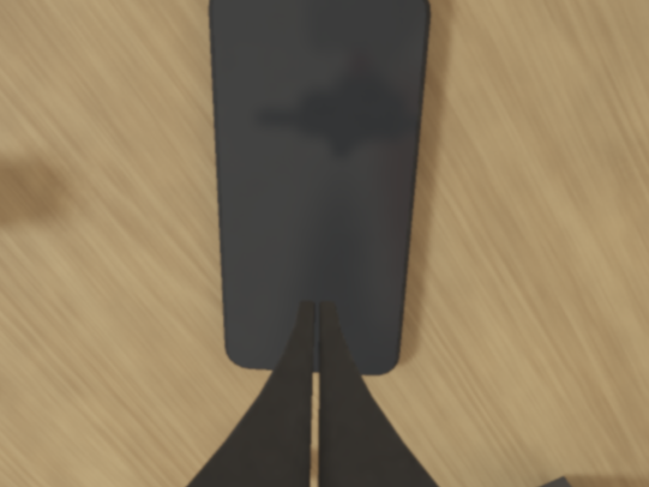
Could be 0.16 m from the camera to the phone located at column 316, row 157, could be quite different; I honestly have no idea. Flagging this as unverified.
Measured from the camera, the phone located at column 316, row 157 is 0.191 m away.
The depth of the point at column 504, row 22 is 0.178 m.
